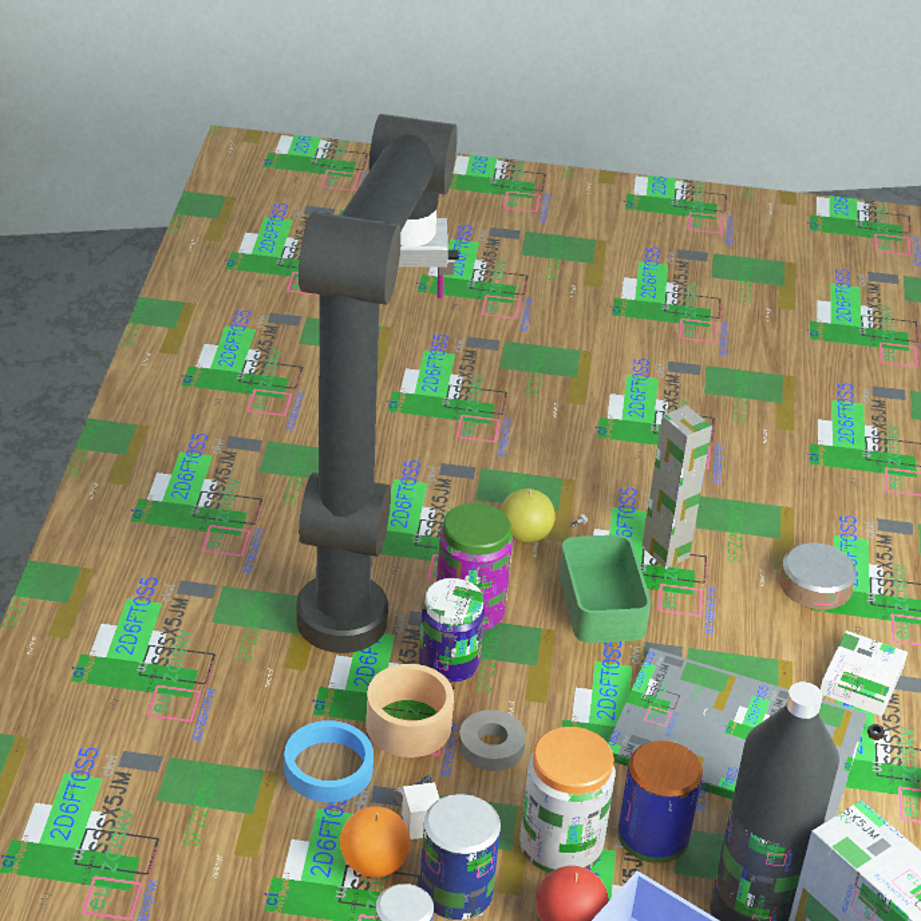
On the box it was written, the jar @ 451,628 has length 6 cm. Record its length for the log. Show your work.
Real size ≈ 6.0 cm (as stated)
Answer: 6.0 cm
